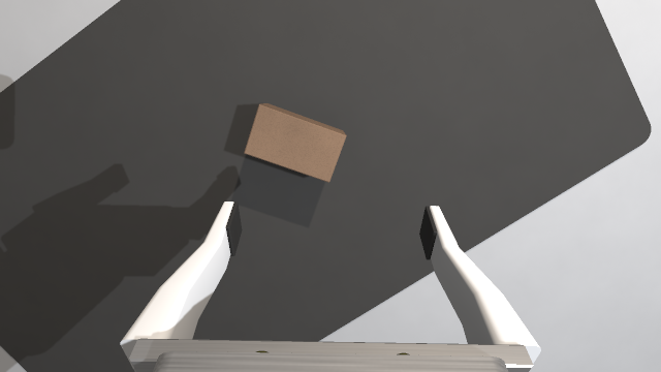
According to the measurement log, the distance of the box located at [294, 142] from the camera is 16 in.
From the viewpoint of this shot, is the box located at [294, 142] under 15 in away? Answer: no
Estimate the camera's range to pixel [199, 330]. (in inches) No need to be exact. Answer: roughly 21 in
